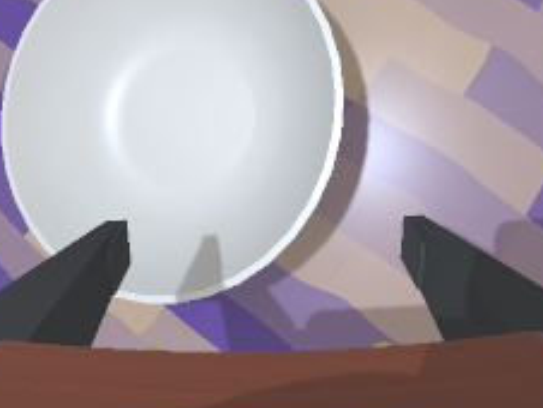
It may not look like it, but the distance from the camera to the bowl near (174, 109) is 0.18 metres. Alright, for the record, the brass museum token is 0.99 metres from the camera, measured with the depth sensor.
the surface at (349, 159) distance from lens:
0.17 metres
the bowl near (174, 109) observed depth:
0.18 metres
